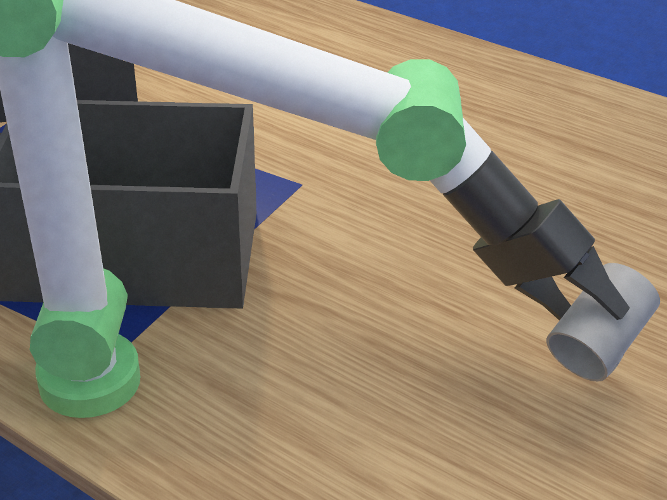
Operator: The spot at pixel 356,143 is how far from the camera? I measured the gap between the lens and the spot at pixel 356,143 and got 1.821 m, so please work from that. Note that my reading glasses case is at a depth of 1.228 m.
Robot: 1.821 m
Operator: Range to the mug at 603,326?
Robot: 1.219 m
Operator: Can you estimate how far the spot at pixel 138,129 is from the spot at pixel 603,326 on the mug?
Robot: 0.718 m
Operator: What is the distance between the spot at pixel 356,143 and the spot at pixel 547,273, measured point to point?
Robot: 0.673 m
